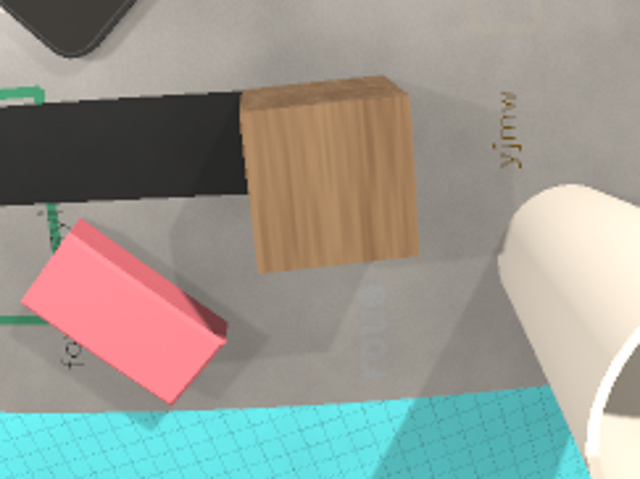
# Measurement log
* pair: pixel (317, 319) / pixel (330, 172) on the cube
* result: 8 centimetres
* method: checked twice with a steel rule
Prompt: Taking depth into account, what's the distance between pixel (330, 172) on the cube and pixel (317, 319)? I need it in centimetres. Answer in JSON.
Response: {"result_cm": 8}

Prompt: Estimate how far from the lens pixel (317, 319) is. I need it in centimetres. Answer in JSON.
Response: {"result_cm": 28.6}

